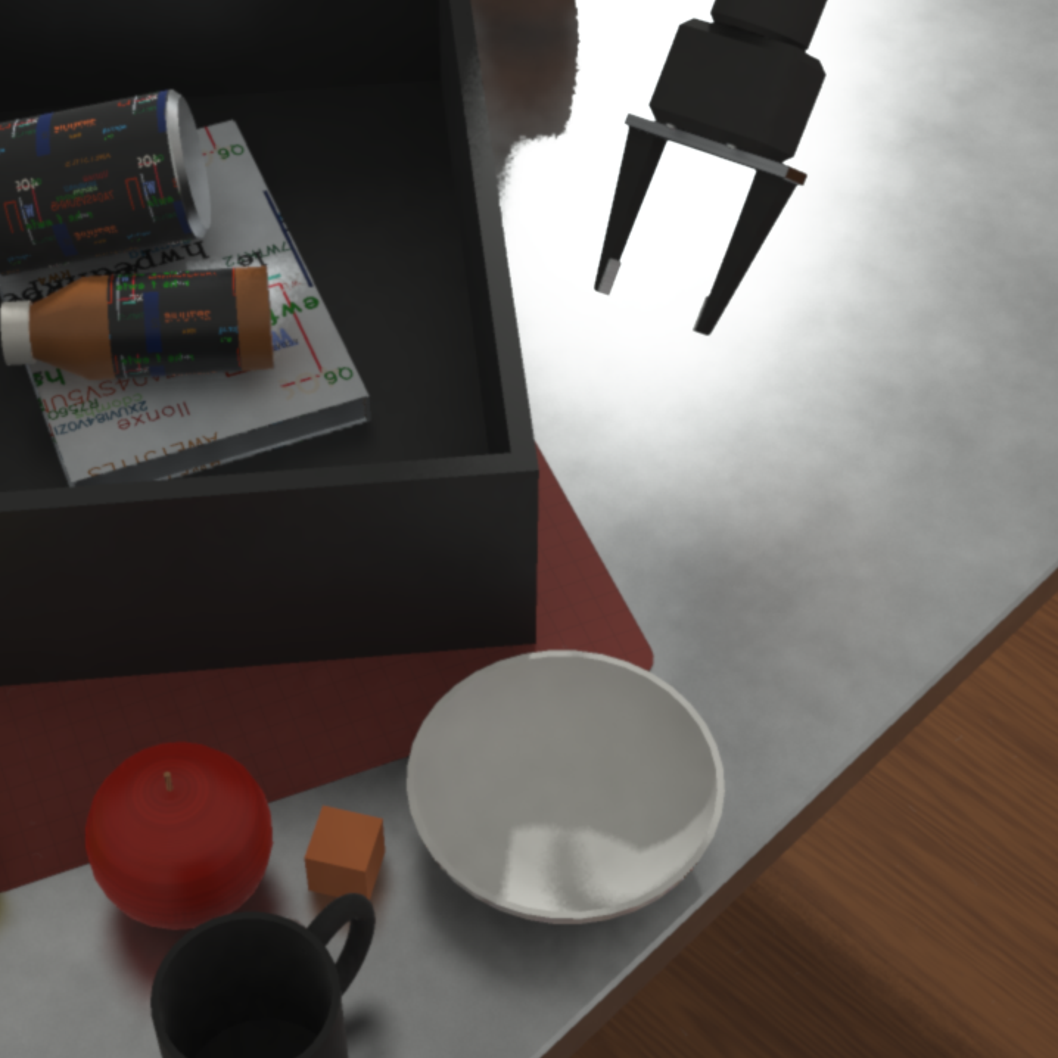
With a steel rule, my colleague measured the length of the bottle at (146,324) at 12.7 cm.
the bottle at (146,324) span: 12.7 cm
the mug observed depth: 90.2 cm
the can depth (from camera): 110.8 cm
